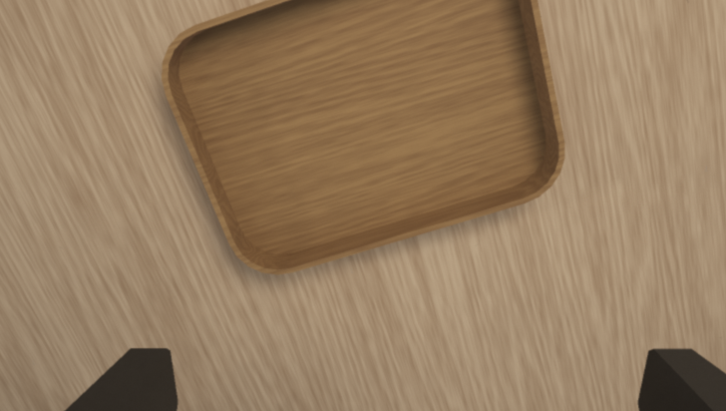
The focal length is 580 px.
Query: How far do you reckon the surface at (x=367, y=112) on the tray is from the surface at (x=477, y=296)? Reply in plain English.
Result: Roughly 11.3cm in a straight line.
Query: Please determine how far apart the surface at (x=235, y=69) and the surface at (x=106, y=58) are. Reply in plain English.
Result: roughly 5.8cm
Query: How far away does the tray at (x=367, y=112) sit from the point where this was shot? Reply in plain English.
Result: 26.4cm or so.
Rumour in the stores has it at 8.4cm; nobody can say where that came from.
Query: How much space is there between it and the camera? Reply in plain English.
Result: Close to 26.4cm.
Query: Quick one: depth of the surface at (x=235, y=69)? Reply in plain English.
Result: 25.5cm, roughly.
